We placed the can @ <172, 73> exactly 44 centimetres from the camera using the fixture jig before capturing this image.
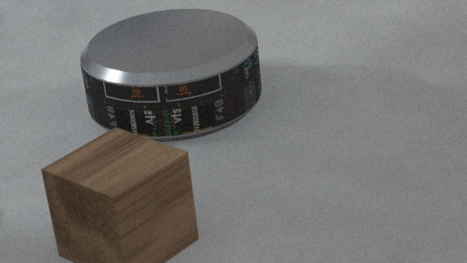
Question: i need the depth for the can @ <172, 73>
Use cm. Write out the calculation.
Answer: Depth = 44.0 cm (your figure)
So the depth is 44.0 cm.
